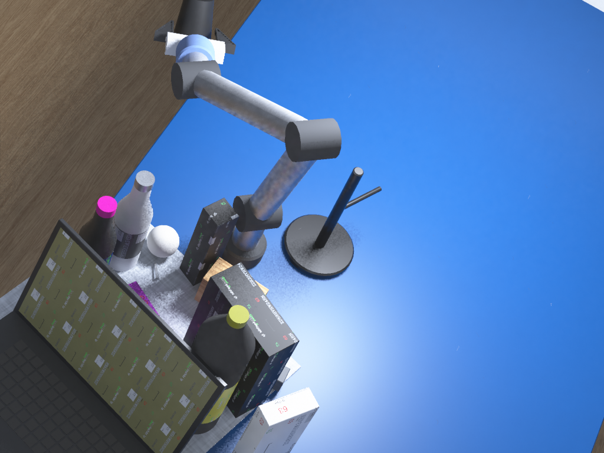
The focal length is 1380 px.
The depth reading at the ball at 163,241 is 231cm.
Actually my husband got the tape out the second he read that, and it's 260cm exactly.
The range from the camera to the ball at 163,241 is 260cm.
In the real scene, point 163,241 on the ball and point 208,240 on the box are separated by 13cm, point to point.
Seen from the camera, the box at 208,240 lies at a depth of 251cm.
